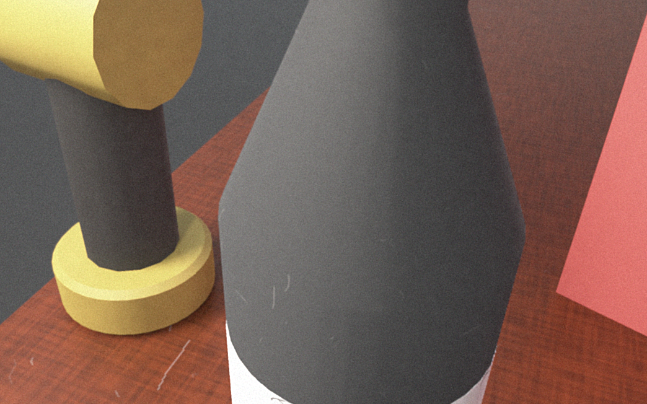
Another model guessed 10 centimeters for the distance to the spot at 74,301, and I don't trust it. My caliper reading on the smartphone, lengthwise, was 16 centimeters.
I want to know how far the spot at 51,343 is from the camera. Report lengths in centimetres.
about 36.1 centimeters

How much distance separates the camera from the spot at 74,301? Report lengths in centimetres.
about 36 centimeters

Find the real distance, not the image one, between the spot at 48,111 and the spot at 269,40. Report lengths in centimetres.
about 114.6 centimeters

